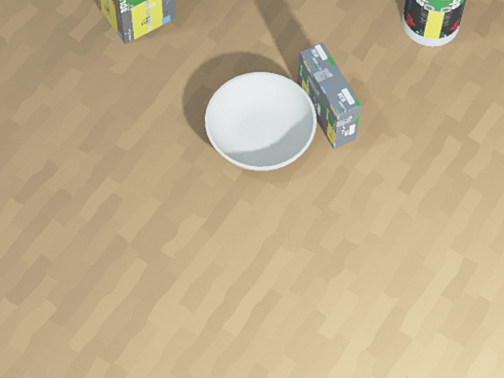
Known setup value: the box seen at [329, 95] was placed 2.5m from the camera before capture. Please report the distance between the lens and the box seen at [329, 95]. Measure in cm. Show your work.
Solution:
Depth ≈ 250.0 cm, as given
Answer: 250.0 cm
